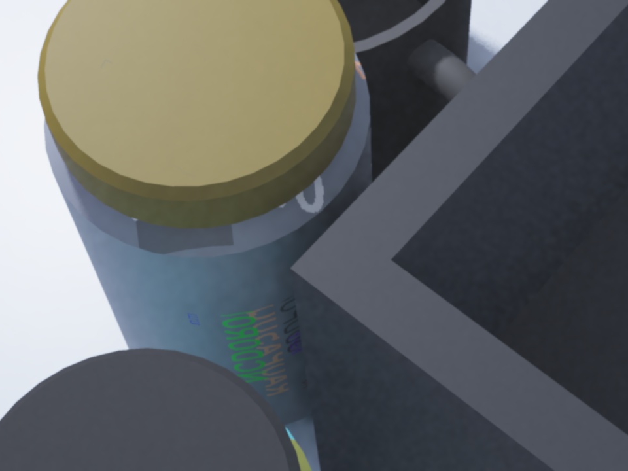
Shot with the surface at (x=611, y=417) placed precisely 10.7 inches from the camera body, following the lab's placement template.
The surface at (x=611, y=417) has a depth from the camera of 10.7 inches.
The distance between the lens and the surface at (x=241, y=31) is 8.1 inches.
